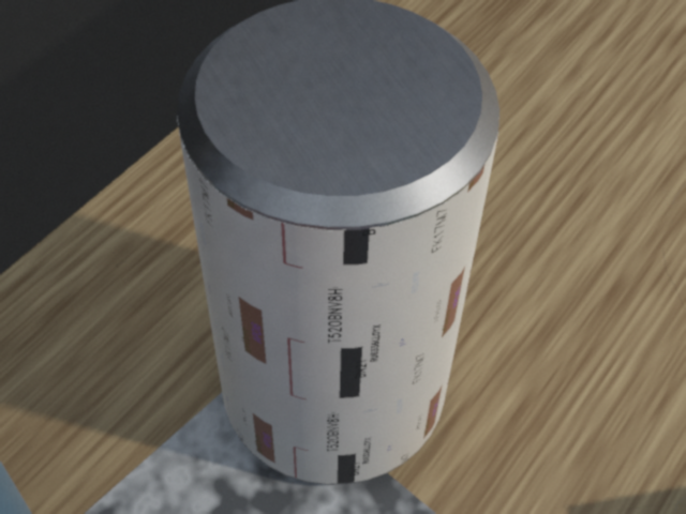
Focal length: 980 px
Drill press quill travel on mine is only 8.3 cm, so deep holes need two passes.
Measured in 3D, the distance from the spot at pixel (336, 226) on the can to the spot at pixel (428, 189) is 1.9 cm.
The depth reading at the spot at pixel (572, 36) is 39.5 cm.
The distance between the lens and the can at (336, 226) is 18.1 cm.
